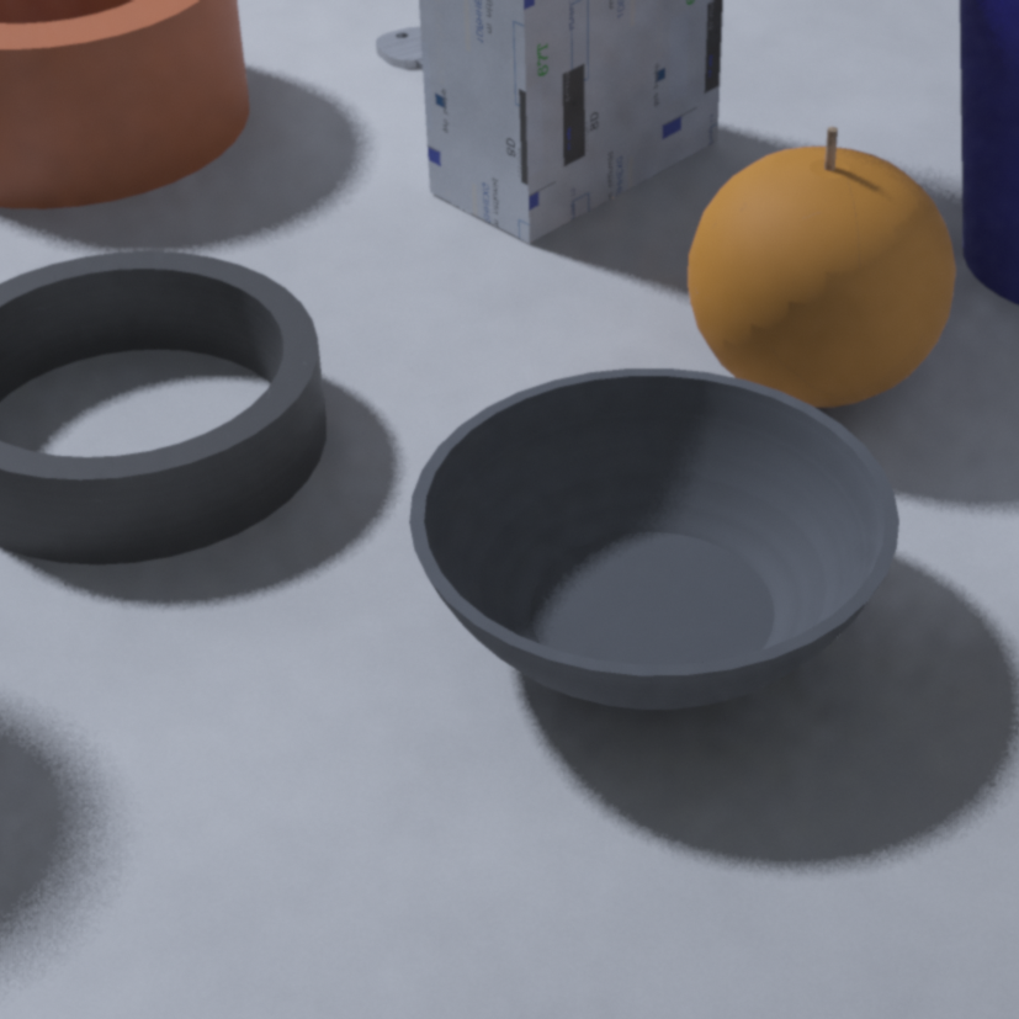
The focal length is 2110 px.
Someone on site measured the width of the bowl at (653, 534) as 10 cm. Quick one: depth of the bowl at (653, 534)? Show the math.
Actual span ~ 10.0 cm (given)
Edge pixels: (413, 539), (897, 539)
Apparent span = 897 - 413 = 484 px
Depth = focal length * actual span / apparent span = 2110 * 10.0 / 484 = 43.6 cm
